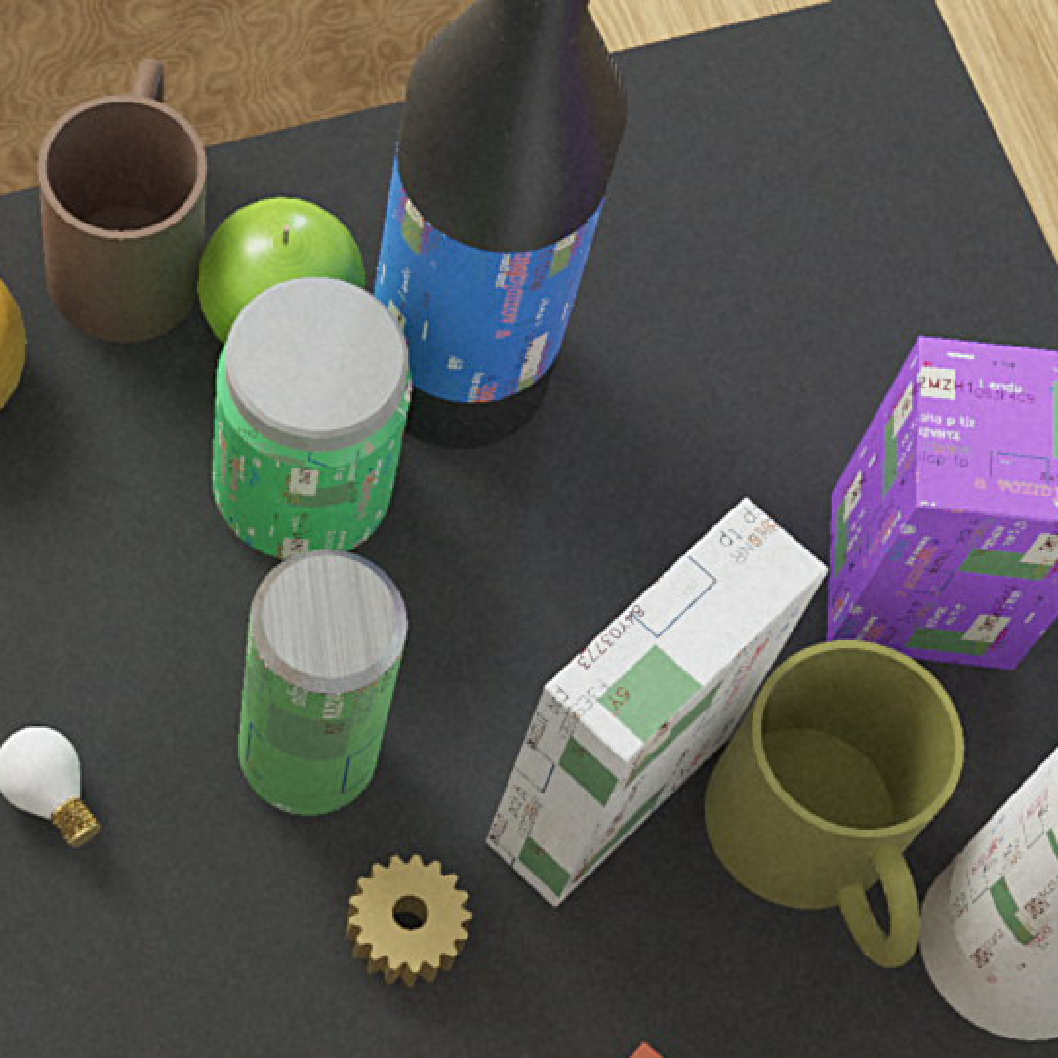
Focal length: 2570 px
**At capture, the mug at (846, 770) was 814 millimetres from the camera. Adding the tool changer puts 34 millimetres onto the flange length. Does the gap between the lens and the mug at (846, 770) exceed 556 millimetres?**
Yes.

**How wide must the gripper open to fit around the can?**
41 millimetres.

